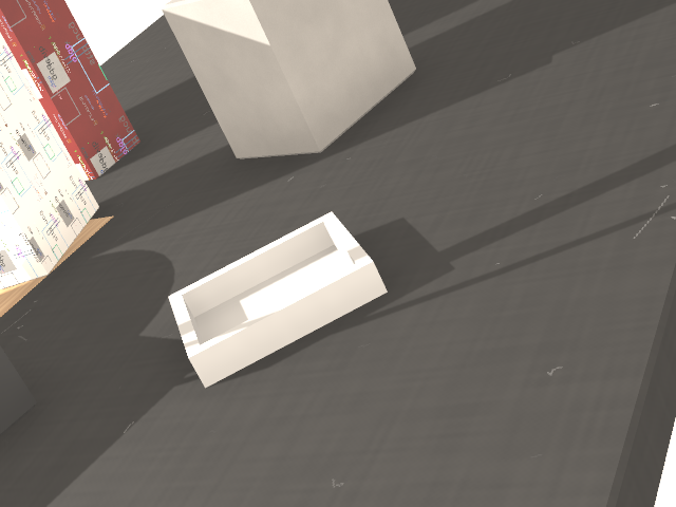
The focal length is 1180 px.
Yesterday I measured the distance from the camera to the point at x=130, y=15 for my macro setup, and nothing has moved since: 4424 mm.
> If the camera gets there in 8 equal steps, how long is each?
That comes to 553 mm.
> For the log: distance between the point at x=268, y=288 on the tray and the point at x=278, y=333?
I get 61 mm.
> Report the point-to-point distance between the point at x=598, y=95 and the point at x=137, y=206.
331 mm
